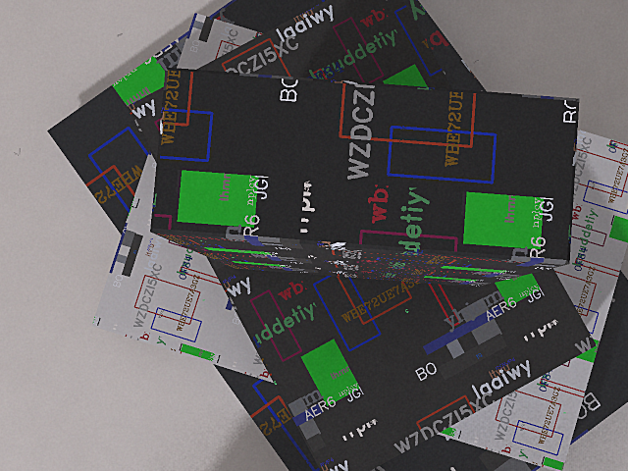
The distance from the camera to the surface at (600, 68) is 0.465 meters.
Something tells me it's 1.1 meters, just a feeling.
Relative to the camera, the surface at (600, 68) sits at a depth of 0.465 meters.
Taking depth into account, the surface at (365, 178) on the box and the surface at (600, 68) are 0.273 meters apart.
